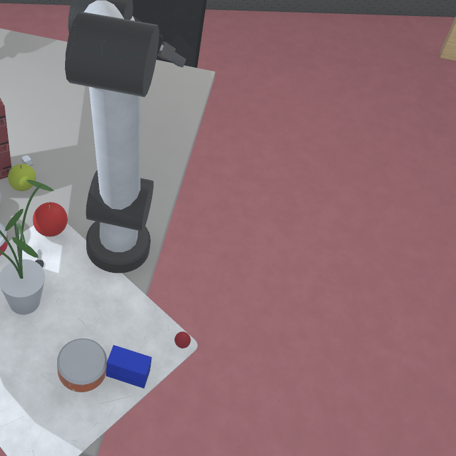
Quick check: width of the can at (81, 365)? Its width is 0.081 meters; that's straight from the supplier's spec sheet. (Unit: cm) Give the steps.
Physical size ≈ 8.1 cm (as stated)
So the width is 8.1 cm.
